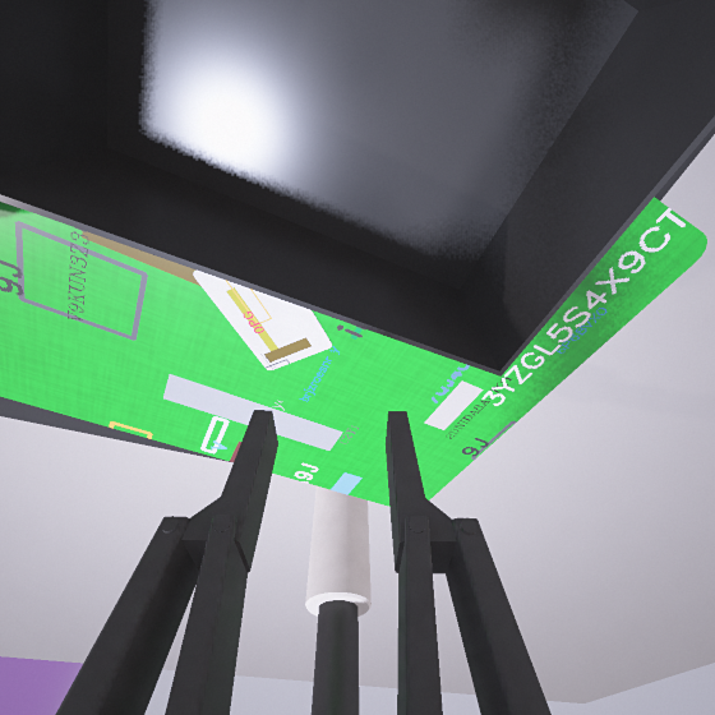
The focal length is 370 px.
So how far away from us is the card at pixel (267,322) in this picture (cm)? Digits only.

24.6

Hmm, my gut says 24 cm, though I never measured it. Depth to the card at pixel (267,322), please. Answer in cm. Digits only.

24.6

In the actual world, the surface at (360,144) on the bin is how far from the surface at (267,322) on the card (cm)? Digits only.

12.1

